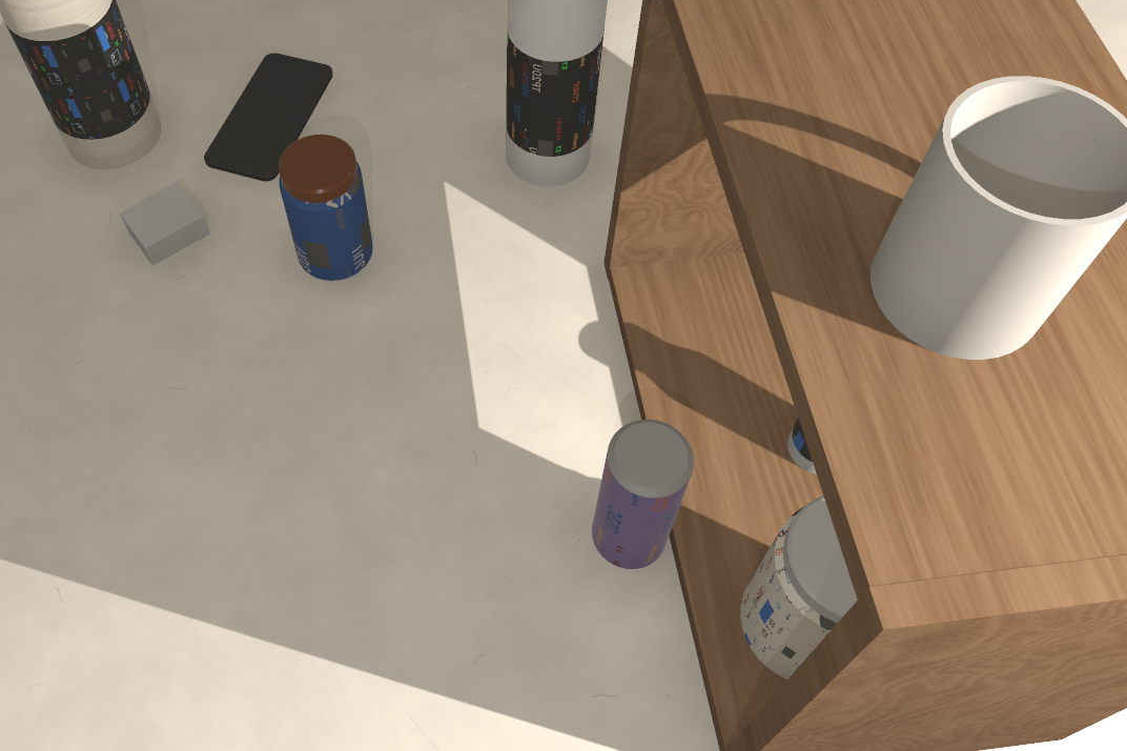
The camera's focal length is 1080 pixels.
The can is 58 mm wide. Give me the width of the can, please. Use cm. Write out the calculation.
Actual size: about 5.8 cm (as stated)
There's nothing to calculate: the width is 5.8 cm.
